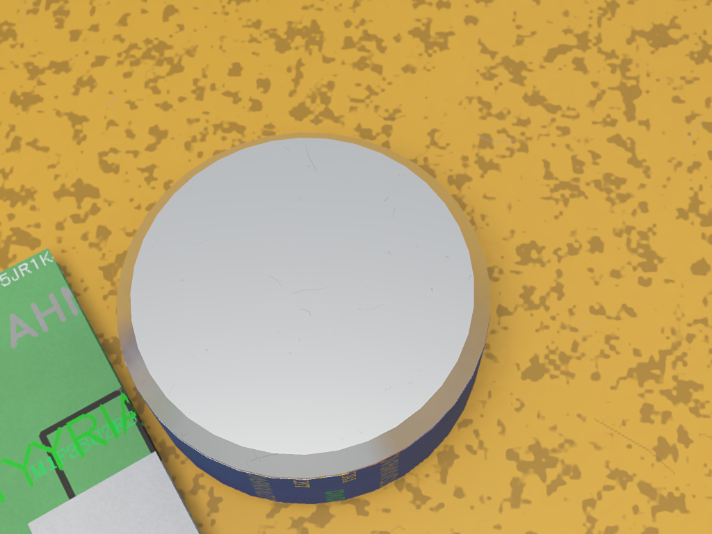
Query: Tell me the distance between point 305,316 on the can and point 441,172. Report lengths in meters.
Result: 0.07 meters
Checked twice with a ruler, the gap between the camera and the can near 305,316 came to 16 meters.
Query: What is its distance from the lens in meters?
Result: About 0.23 meters, going by the photo. Is 16 meters a typo?
